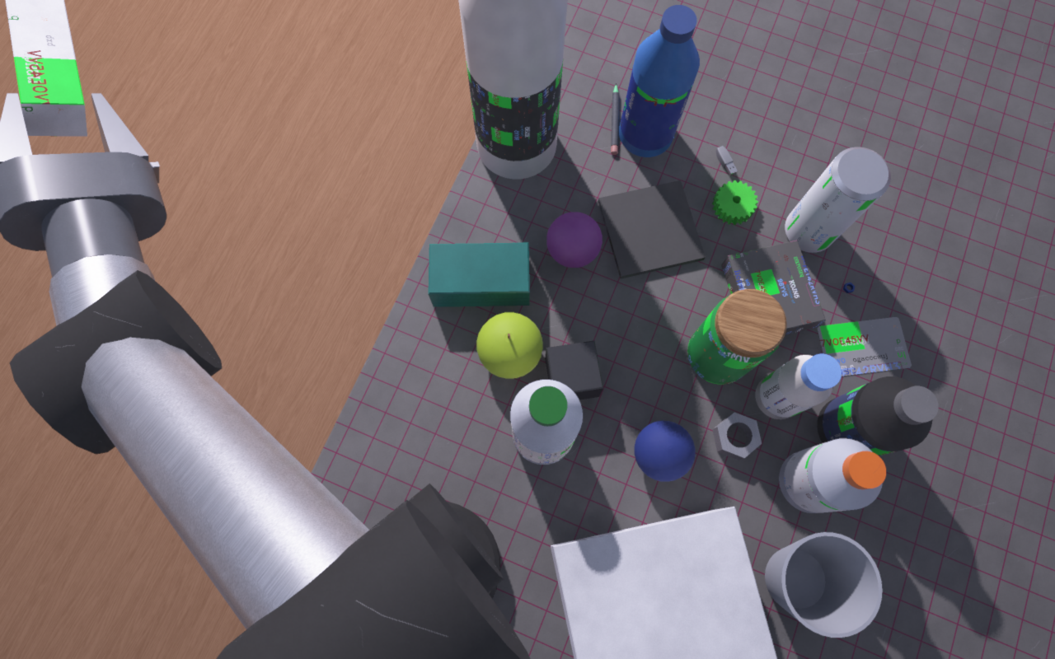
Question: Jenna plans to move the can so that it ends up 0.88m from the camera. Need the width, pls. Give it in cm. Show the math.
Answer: Distance ≈ 69.1 cm
Opposite edges: (817, 180), (856, 219)
Apparent size = √((856 − 817)² + (219 − 180)²) = 55 px
Focal length ≈ 750 px
Physical size = distance × apparent size ÷ focal length = 69.1 × 55 ÷ 750 = 5.1 cm
